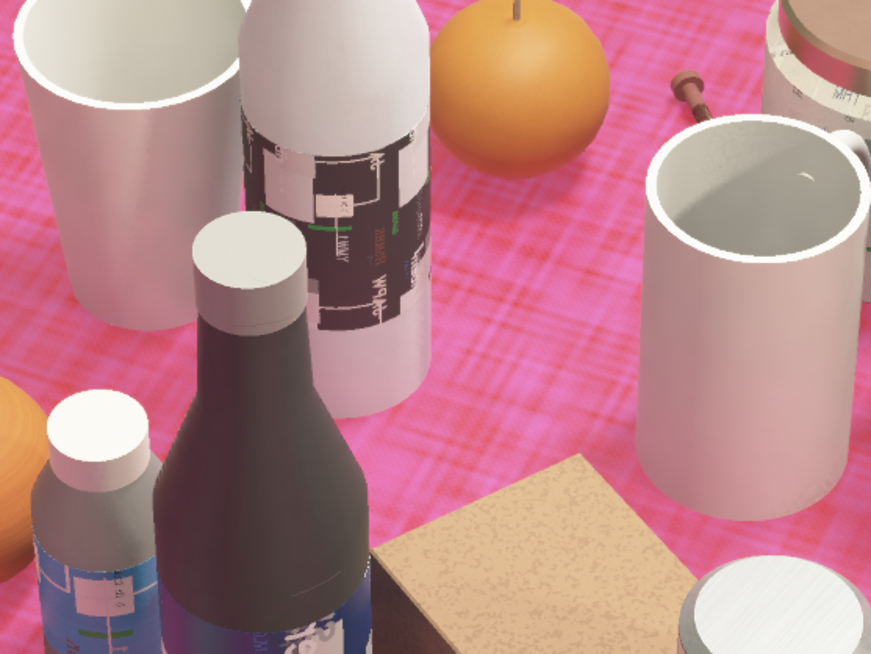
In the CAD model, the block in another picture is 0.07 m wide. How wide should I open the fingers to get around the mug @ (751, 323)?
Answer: 0.07 m.
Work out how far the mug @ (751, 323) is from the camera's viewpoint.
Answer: 1.26 m.
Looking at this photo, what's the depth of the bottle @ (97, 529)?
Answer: 1.22 m.
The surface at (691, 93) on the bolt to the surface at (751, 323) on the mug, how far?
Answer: 0.22 m.
